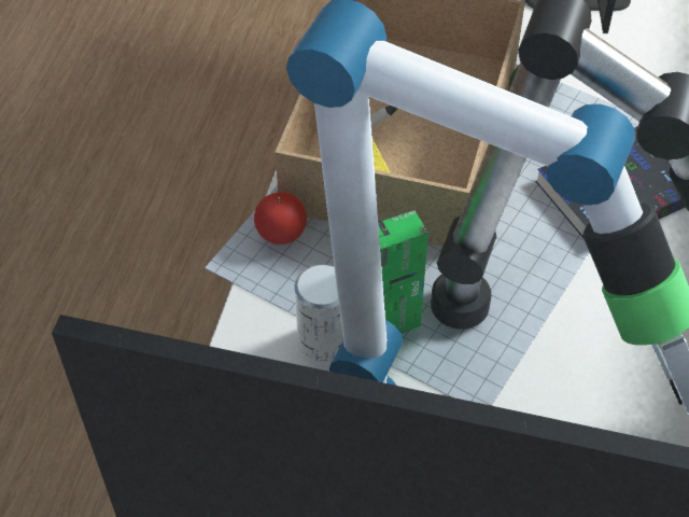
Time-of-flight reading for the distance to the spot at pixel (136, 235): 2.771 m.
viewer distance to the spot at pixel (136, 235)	2.771 m
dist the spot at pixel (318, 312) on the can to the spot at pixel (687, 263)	0.527 m
